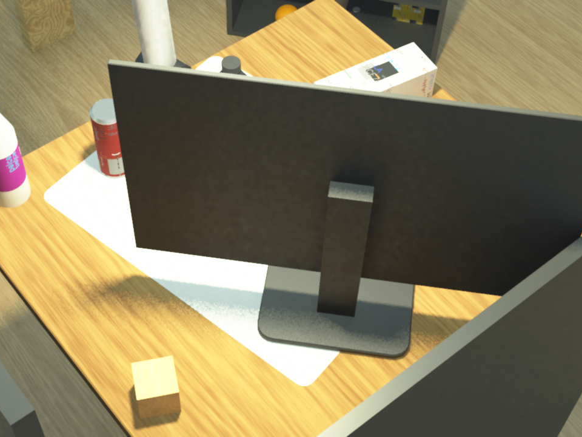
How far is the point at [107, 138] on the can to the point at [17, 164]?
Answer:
0.14 m
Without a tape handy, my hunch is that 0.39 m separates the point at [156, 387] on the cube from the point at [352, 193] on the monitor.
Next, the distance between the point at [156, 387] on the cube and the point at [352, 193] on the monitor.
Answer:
0.37 m
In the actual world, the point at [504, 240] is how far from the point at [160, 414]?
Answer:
0.51 m
